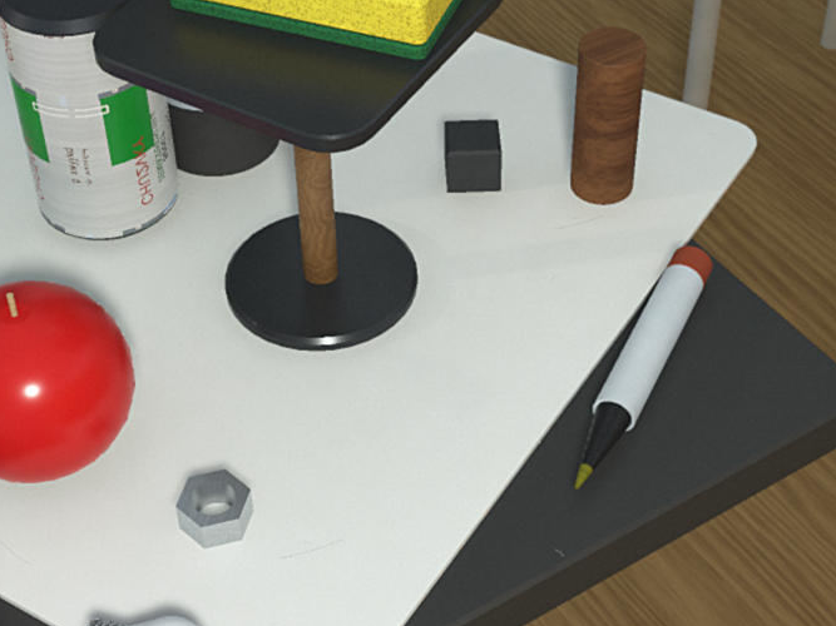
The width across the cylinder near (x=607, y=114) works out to 2.9cm.
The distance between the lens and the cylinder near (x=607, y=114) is 76cm.
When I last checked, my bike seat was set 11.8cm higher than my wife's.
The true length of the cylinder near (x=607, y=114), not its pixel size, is 8.5cm.
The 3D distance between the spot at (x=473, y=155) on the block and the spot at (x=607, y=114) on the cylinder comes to 6.7cm.
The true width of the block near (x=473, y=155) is 2.6cm.
